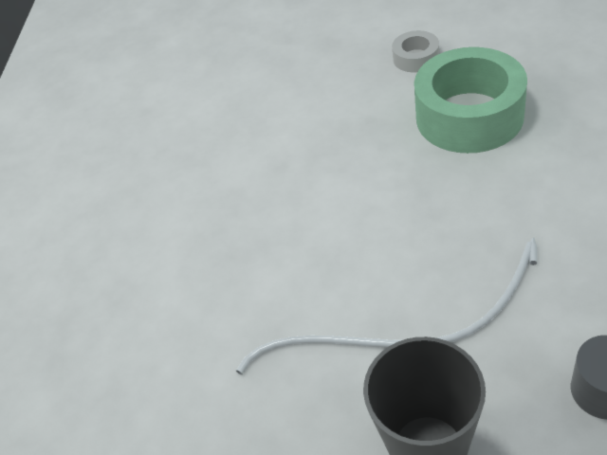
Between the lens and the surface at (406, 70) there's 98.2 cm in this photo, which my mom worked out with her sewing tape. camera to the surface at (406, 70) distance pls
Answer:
98.2 cm
